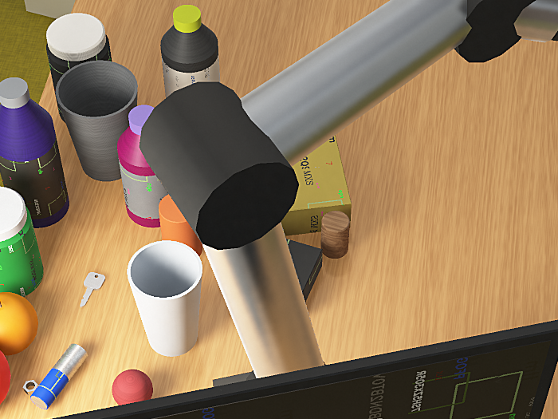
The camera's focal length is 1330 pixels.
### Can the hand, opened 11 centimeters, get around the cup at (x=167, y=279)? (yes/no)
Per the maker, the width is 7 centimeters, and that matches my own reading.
yes

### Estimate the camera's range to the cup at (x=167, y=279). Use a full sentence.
The cup at (x=167, y=279) has a depth from the camera of 143 centimeters.

